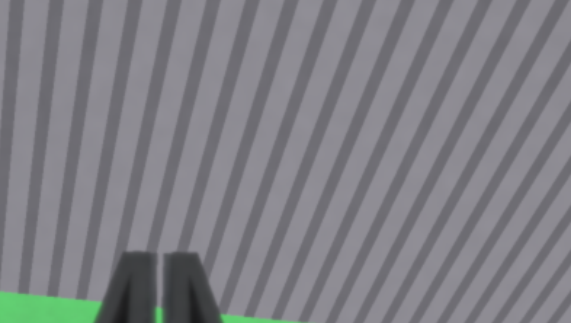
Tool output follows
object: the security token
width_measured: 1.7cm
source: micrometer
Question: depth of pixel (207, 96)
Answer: about 38.6cm

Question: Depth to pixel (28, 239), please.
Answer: about 43.4cm

